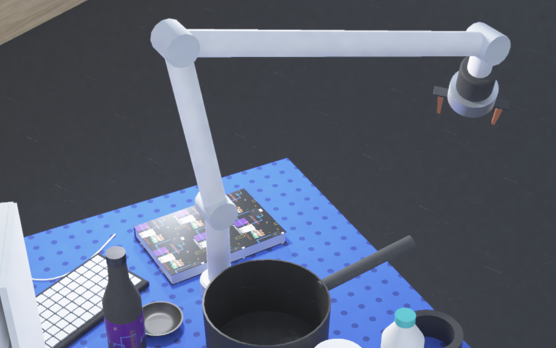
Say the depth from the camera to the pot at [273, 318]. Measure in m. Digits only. 1.6
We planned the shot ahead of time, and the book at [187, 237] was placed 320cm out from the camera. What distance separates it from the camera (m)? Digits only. 3.2
